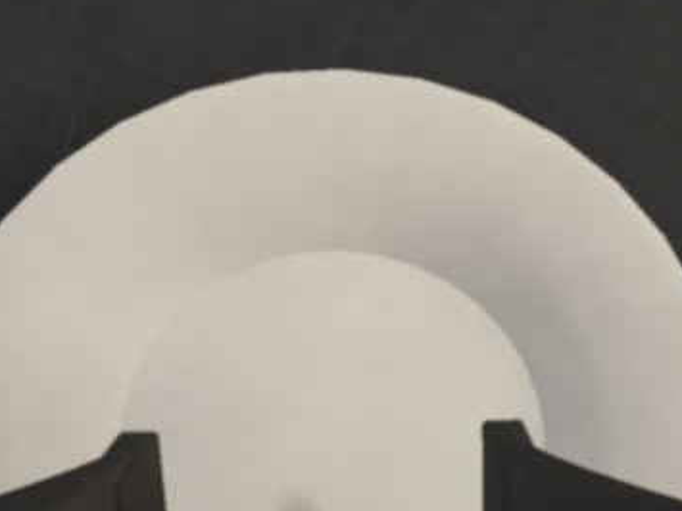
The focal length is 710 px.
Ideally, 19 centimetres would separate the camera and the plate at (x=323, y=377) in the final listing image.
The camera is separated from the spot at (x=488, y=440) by 11 centimetres.
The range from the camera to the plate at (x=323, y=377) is 17 centimetres.
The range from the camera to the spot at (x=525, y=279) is 16 centimetres.
